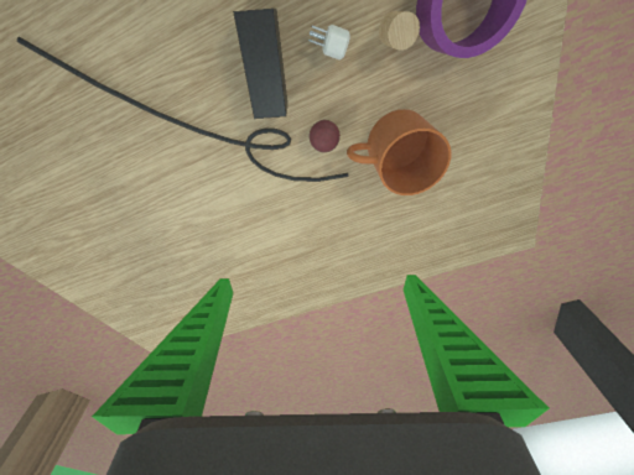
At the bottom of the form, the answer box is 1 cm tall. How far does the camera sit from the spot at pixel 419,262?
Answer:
58 cm
